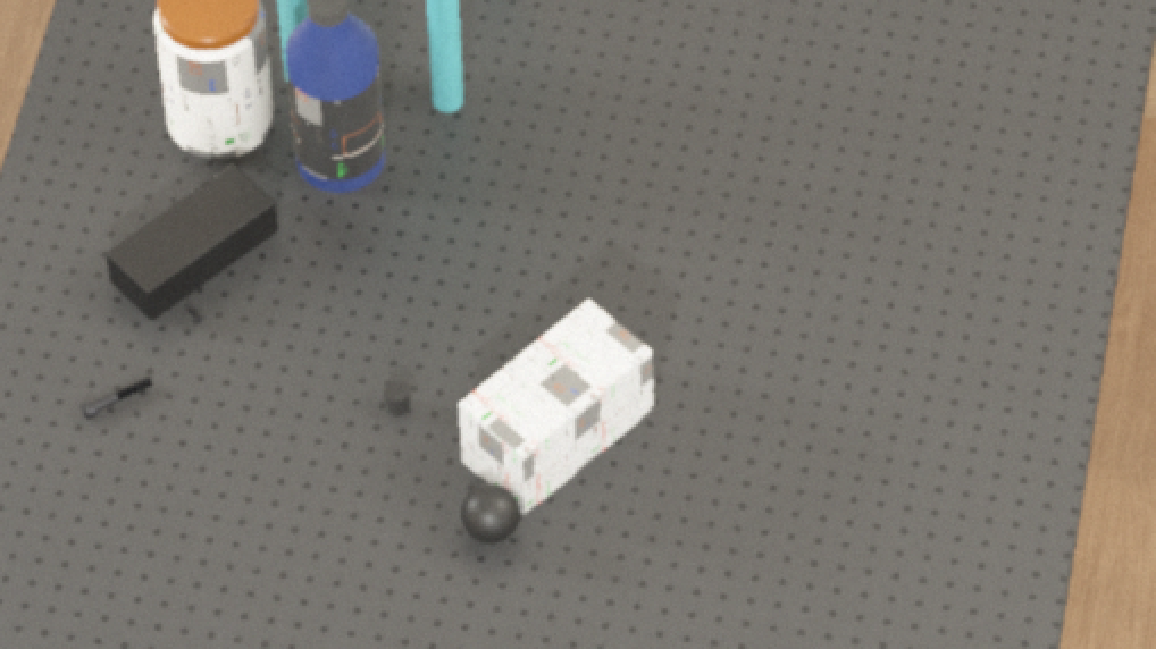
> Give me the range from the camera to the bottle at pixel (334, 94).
about 3.8 metres
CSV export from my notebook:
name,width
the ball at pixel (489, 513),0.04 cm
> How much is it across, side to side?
Roughly 0.04 metres. The 0.04 cm figure must have the wrong number or unit.
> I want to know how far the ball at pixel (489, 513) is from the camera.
about 3.66 metres
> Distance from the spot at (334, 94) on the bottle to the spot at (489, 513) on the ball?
about 0.35 metres
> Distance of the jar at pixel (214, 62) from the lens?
about 3.82 metres
